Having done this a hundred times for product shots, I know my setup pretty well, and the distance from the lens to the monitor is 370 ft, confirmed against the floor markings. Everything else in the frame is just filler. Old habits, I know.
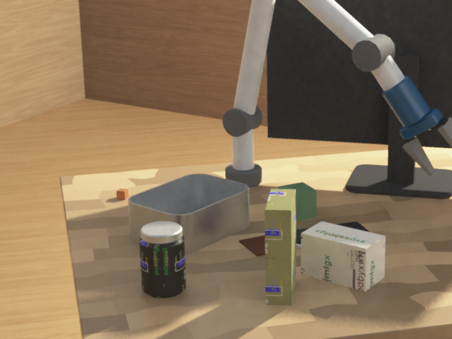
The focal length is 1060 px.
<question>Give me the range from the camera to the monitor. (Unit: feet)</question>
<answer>It looks closer to 7.2 ft, so I'd double-check that 370 ft.</answer>
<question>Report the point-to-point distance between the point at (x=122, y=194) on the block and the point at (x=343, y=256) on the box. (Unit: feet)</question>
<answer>2 ft</answer>
